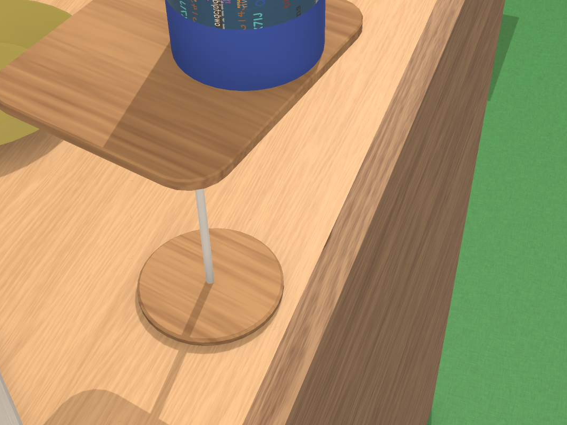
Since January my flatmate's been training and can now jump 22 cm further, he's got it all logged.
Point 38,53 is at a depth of 53 cm.
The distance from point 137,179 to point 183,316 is 16 cm.
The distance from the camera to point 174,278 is 69 cm.
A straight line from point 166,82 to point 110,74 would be 3 cm long.
